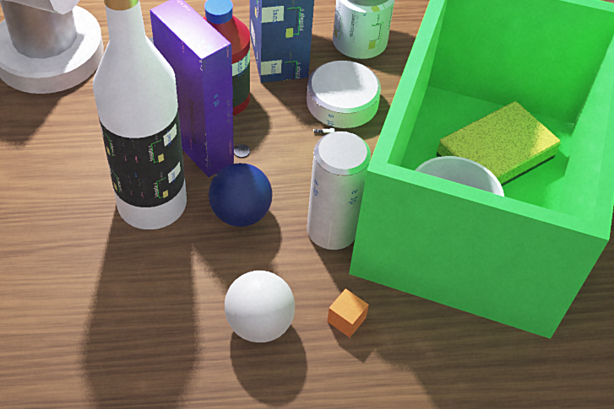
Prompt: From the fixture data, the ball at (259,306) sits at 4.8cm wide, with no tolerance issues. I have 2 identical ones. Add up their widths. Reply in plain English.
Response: It works out to 9.6cm.

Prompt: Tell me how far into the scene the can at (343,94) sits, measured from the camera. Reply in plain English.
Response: The range from the camera to the can at (343,94) is 72.5cm.

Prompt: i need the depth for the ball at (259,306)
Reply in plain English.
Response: Relative to the camera, the ball at (259,306) sits at a depth of 56.9cm.

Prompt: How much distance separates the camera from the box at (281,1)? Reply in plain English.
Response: The distance from the camera to the box at (281,1) is 69.9cm.

